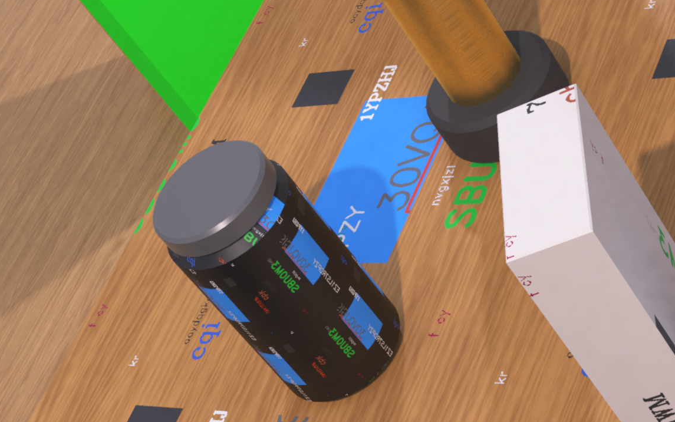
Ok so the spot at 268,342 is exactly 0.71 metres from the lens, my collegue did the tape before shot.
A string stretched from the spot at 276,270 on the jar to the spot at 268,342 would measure 0.04 metres.
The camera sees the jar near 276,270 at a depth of 0.68 metres.
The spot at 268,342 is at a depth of 0.71 metres.
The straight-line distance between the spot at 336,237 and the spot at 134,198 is 1.21 metres.
